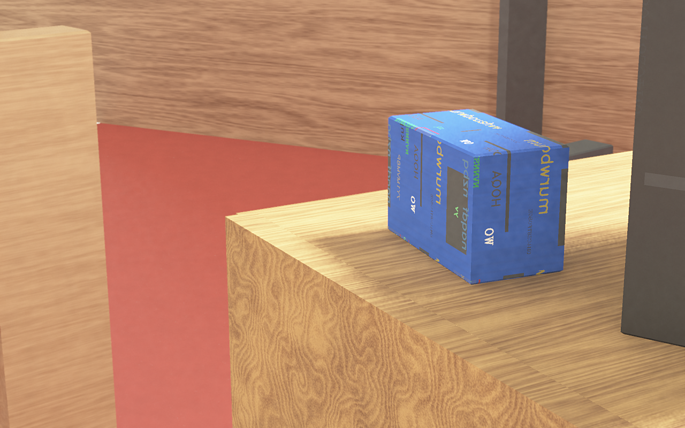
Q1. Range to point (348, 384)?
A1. 40.5 cm

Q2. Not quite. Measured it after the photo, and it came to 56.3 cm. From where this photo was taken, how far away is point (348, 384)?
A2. 56.3 cm

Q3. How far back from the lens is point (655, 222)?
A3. 47.6 cm

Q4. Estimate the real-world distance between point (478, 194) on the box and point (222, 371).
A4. 333.2 cm

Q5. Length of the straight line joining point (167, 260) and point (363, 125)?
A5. 208 cm

